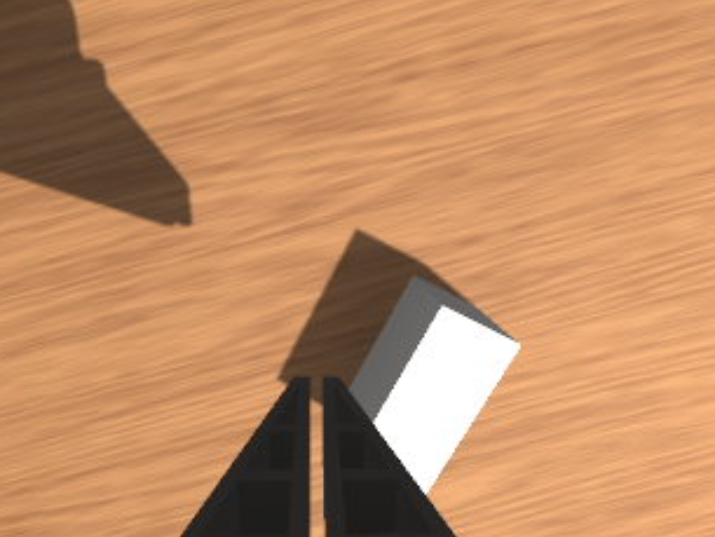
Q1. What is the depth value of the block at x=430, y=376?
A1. Roughly 19.2cm.

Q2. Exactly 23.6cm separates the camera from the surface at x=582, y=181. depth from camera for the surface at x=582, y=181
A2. Using the given value, 23.6cm.

